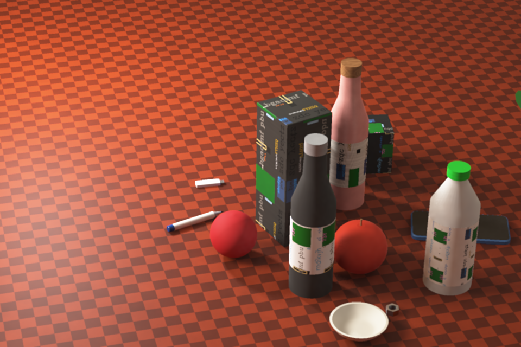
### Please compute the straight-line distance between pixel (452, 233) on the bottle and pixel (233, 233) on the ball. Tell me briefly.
Between pixel (452, 233) on the bottle and pixel (233, 233) on the ball, the distance is 0.3 m.

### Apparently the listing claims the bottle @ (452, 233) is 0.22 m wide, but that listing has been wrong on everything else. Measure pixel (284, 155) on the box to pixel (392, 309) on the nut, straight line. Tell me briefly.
Between pixel (284, 155) on the box and pixel (392, 309) on the nut, the distance is 0.26 m.

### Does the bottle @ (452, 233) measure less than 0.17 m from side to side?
yes

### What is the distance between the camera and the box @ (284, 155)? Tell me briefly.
The box @ (284, 155) has a depth from the camera of 1.78 m.

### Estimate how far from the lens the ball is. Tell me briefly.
The ball has a depth from the camera of 1.79 m.

